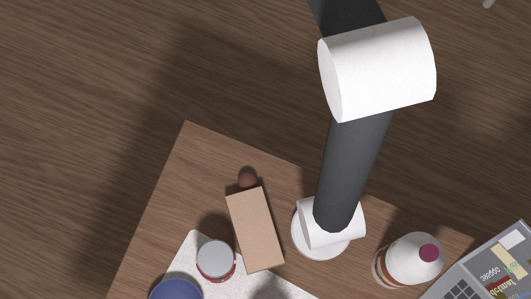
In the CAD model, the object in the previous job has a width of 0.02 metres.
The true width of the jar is 0.07 metres.
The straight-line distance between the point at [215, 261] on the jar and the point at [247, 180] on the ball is 0.21 metres.
